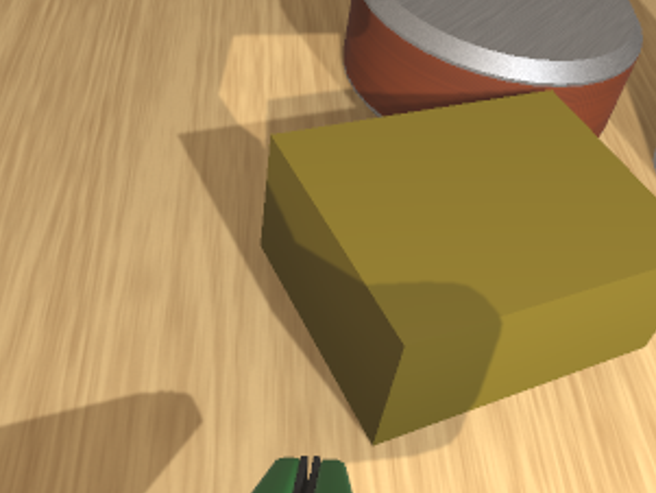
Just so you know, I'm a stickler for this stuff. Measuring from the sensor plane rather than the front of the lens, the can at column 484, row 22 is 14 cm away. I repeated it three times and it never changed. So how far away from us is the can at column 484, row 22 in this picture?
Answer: 14 cm
